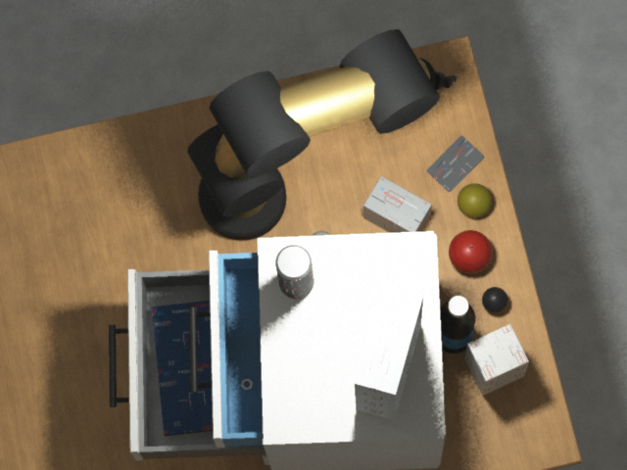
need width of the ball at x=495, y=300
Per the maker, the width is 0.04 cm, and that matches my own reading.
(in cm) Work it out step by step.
0.04 cm can't be right, so I'll go by the picture.
Depth ≈ 367.4 cm
Endpoints: (482, 300), (507, 300)
Size in pixels = 507 − 482 = 25 px
Focal length ≈ 2280 px
Physical size = depth × size in pixels ÷ focal length = 367.4 × 25 ÷ 2280 = 4.0 cm
